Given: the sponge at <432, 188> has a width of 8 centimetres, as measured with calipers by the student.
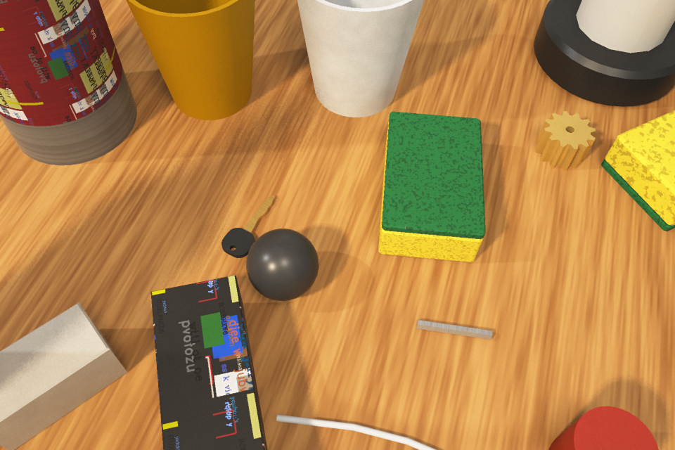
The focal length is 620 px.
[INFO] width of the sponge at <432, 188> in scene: 8 centimetres
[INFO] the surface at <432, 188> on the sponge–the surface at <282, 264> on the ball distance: 14 centimetres
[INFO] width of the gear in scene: 4.5 centimetres
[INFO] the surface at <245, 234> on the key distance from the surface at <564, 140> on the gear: 29.2 centimetres
